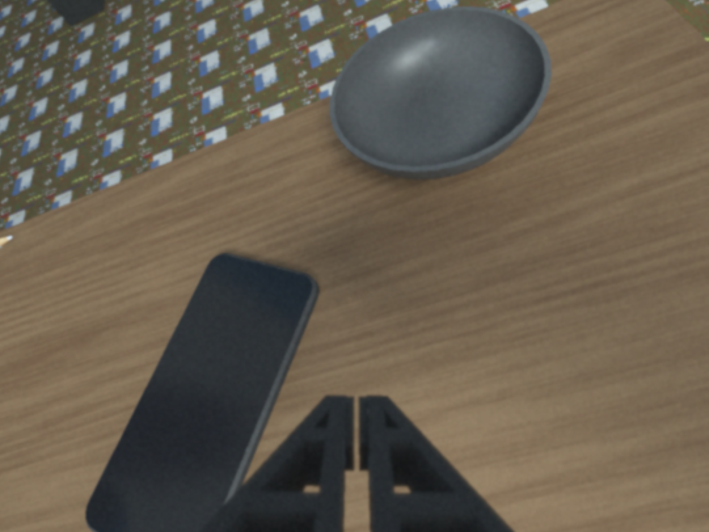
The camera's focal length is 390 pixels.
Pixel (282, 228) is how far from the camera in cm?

Approx. 24.7 cm

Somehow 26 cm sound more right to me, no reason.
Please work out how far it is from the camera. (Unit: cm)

Approx. 24.7 cm

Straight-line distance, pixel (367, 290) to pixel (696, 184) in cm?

Approx. 16.6 cm

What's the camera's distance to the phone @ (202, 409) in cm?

Approx. 20.1 cm

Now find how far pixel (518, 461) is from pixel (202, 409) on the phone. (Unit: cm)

Approx. 15.3 cm

